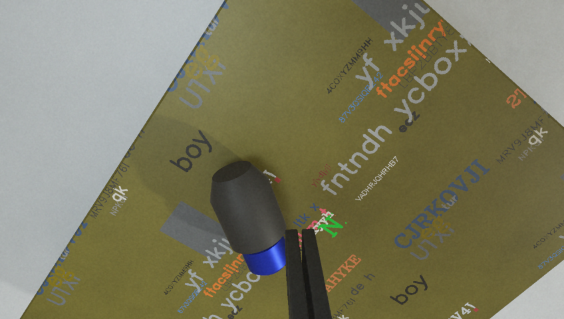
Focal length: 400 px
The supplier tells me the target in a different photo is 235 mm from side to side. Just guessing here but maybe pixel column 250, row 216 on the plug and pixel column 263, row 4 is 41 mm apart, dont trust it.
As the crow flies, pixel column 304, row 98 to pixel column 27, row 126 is 152 mm.
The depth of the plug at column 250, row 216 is 127 mm.
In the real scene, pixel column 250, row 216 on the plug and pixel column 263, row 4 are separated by 64 mm, point to point.
